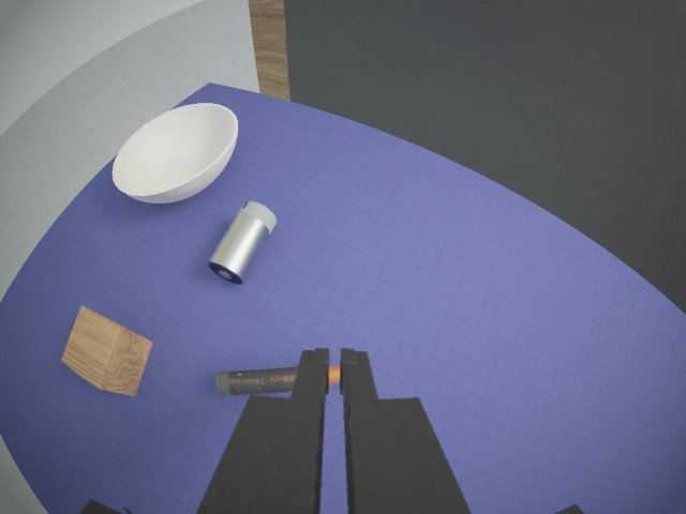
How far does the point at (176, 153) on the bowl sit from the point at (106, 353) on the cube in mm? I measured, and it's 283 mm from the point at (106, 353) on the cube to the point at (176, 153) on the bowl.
You said it's 283 mm.
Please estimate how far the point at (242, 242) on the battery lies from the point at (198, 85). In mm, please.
I get 2345 mm.
